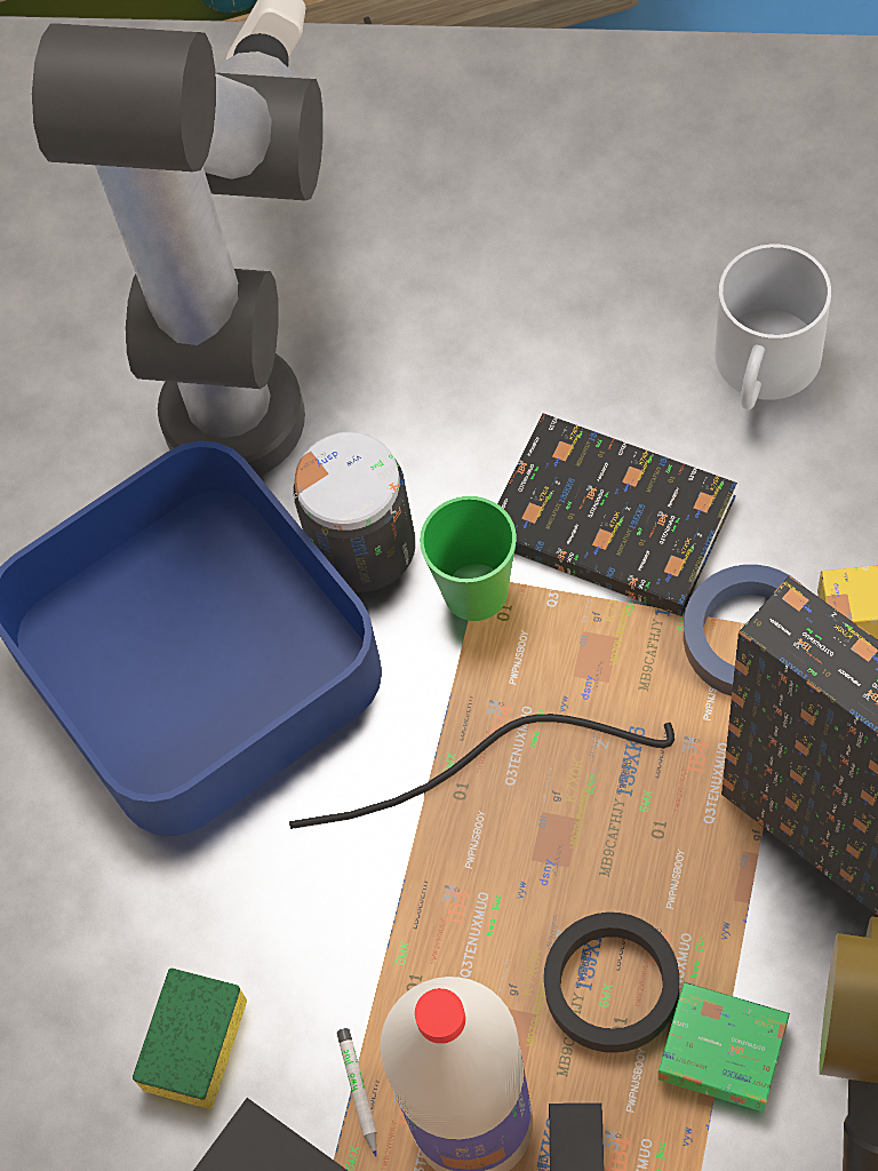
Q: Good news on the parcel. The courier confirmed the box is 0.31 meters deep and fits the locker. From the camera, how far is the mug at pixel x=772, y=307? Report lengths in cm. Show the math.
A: Physical span ≈ 12.9 cm
Opposite edges: (767, 399), (777, 245)
Span in pixels = √((777 - 767)² + (399 - 245)²) = 154 px
Focal length ≈ 2190 px
Distance from the camera = focal length · physical span / span in pixels = 2190 · 12.9 / 154 = 183.4 cm
